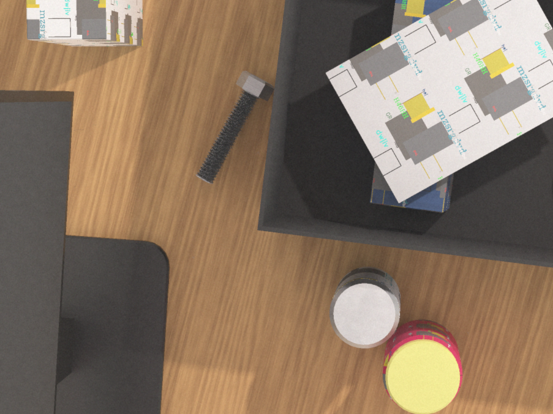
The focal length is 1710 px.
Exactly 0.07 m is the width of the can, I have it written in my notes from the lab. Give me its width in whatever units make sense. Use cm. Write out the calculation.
Real span ≈ 7.0 cm (from the question)
Answer: 7.0 cm
